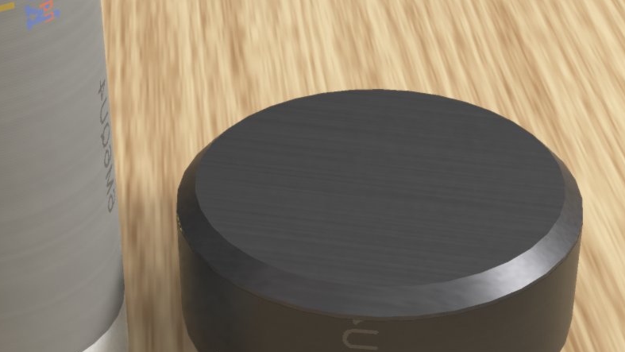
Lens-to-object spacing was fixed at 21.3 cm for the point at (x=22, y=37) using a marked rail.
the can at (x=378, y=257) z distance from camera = 24 cm.
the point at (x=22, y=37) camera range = 21.3 cm.
